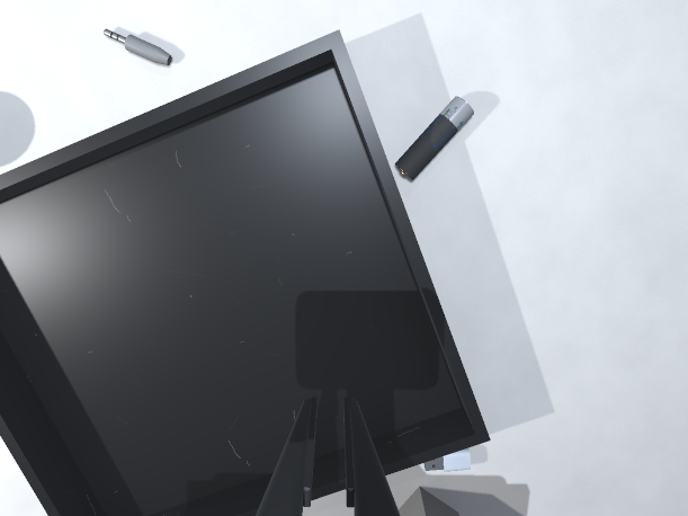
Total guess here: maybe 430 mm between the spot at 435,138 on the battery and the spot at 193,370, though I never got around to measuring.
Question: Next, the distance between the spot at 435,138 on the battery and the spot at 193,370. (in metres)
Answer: roughly 0.207 m

